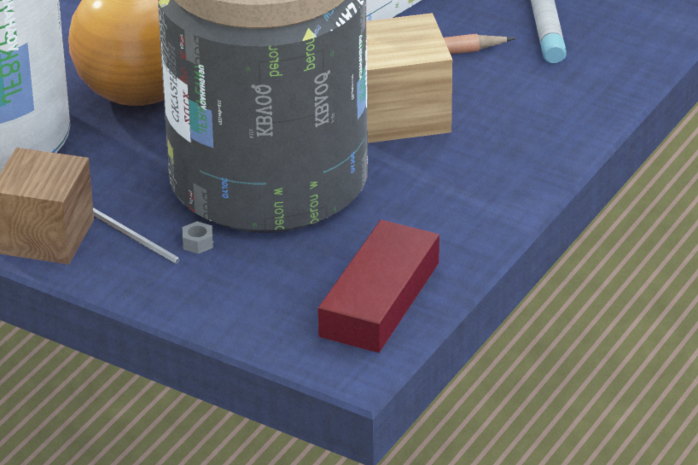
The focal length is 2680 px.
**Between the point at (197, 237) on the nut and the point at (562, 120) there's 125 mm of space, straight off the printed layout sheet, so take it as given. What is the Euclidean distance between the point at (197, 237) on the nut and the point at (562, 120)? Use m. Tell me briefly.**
From what you told me, 0.125m.

